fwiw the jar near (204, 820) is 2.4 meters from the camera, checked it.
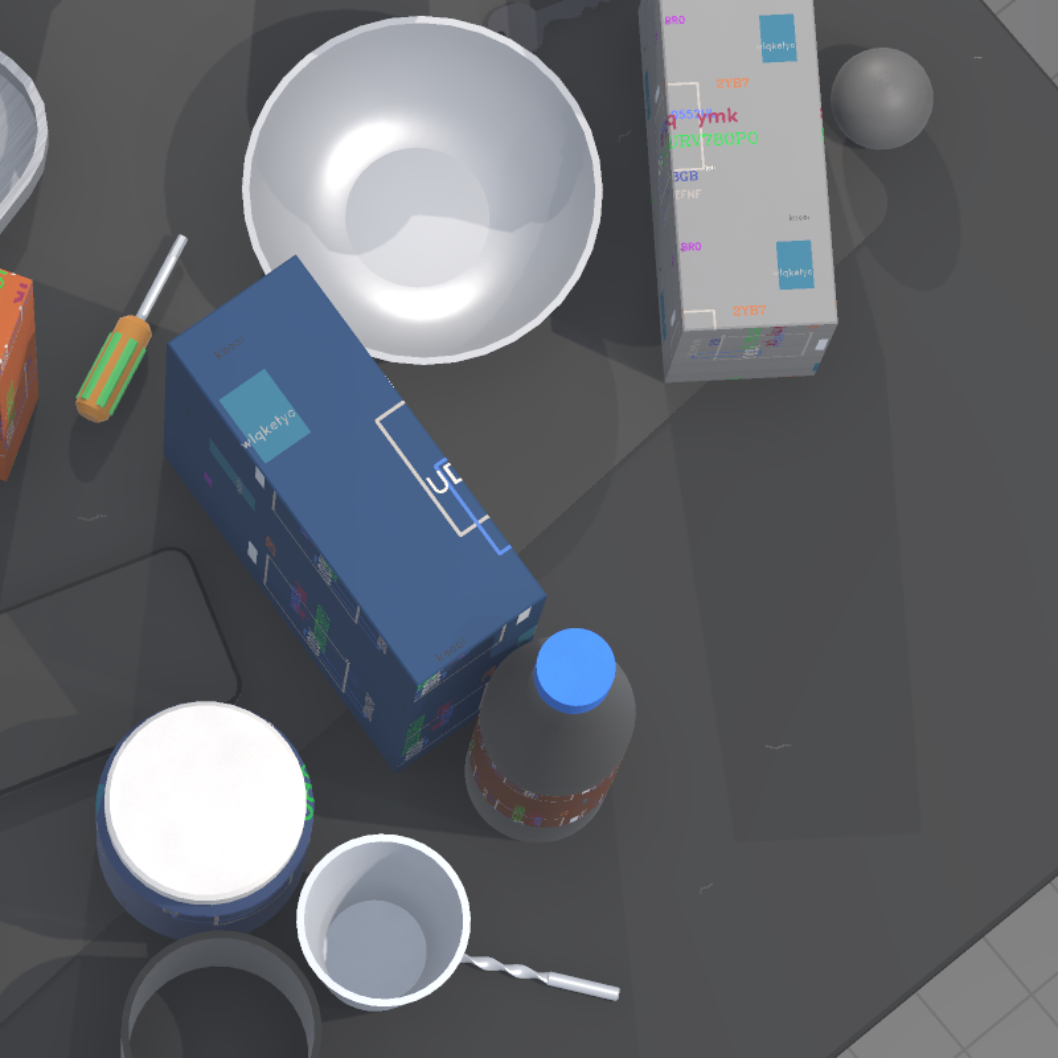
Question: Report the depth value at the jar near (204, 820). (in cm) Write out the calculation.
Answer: Depth = 240.0 cm (from the question)
So the depth is 240.0 cm.
